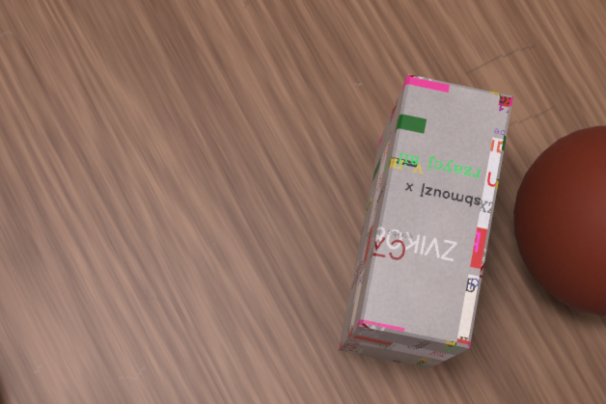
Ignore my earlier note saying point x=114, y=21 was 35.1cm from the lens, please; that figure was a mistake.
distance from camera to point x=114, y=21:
44cm
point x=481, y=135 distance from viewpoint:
35.5cm
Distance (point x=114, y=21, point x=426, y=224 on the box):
14.3cm
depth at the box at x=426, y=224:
35cm
